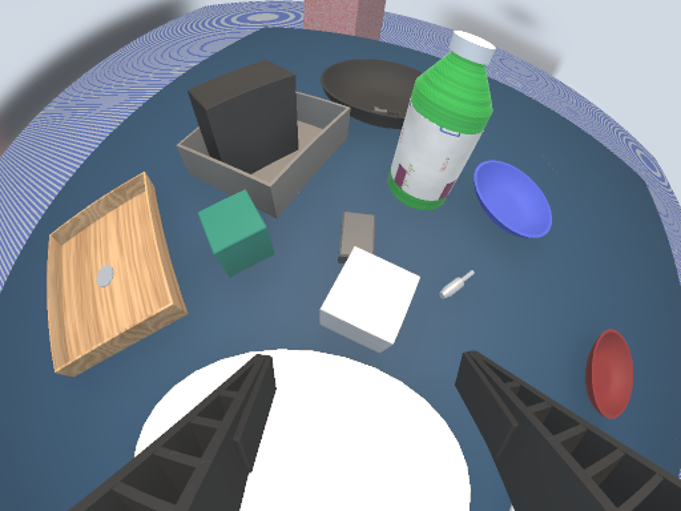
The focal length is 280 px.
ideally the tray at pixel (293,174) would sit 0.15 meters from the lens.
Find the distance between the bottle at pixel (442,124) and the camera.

Around 0.17 meters

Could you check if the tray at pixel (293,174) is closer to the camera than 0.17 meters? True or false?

False

